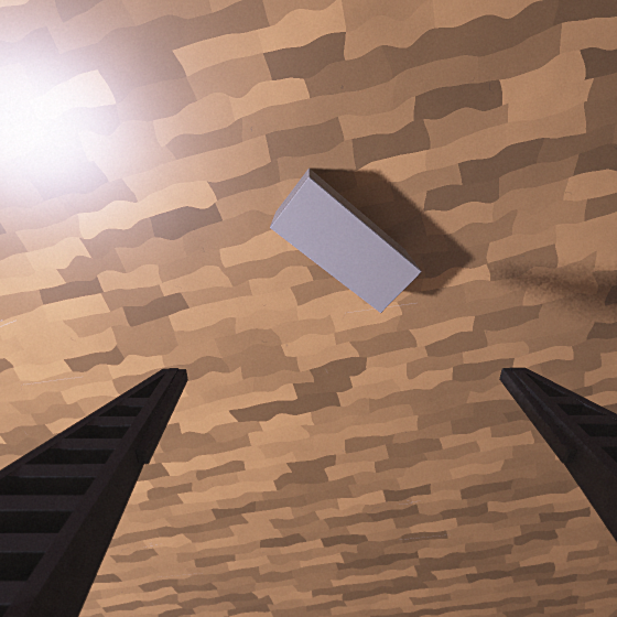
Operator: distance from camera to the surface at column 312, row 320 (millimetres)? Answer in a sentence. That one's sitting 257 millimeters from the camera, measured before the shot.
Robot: The range from the camera to the surface at column 312, row 320 is 257 millimeters.
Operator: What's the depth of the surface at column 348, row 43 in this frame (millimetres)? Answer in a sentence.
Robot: The camera sees the surface at column 348, row 43 at a depth of 191 millimeters.
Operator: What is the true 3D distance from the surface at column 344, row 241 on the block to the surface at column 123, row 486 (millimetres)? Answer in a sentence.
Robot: Taking depth into account, the surface at column 344, row 241 on the block and the surface at column 123, row 486 are 147 millimeters apart.
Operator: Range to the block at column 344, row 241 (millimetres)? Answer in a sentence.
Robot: The depth of the block at column 344, row 241 is 193 millimeters.
